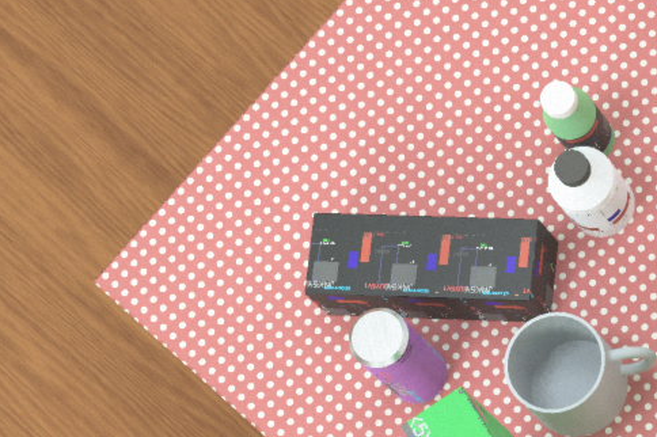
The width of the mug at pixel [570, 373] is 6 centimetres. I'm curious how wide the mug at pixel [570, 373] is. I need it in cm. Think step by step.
True size ≈ 6.0 cm (as stated)
So the width is 6.0 cm.
